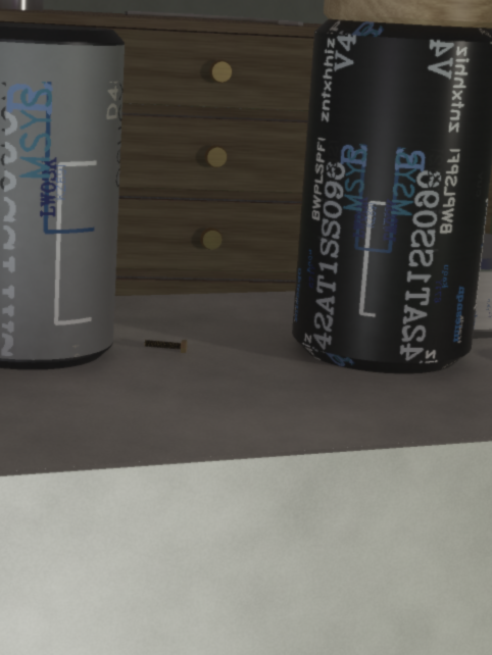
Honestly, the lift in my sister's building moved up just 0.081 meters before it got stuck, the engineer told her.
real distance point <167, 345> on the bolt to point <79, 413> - 0.09 meters
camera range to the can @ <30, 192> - 0.466 meters
